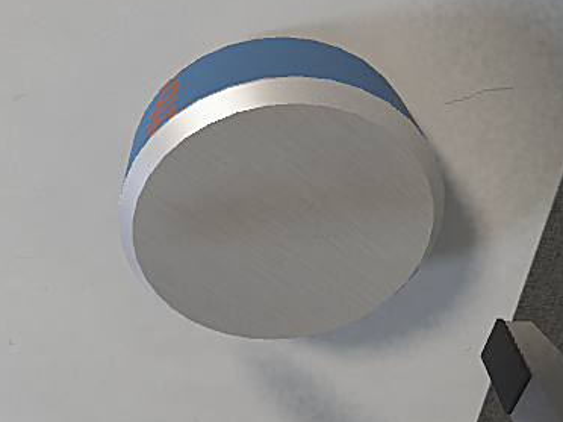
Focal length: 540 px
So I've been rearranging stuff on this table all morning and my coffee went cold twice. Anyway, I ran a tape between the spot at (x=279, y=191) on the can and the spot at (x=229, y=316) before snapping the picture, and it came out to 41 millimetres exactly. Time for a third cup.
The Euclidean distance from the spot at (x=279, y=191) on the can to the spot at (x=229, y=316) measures 41 millimetres.
